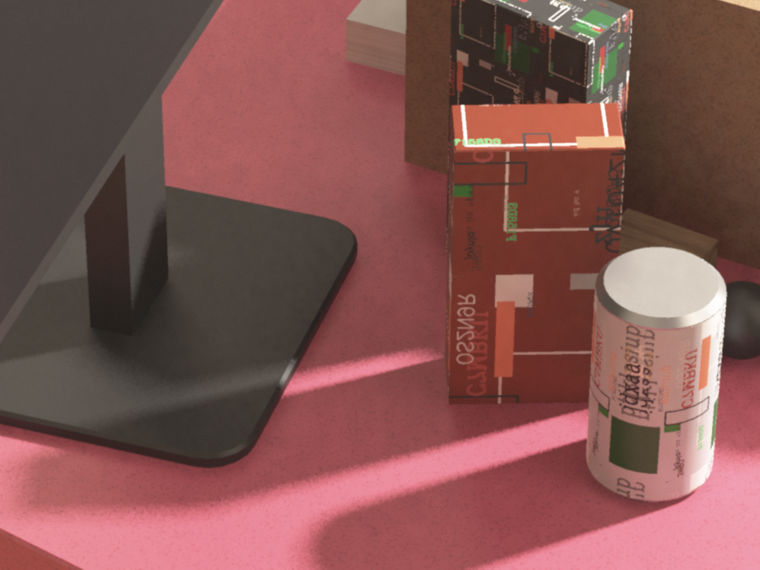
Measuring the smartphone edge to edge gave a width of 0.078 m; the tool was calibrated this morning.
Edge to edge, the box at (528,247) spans 0.09 m.
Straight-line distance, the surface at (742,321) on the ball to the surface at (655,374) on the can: 0.14 m.
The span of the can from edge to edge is 0.07 m.
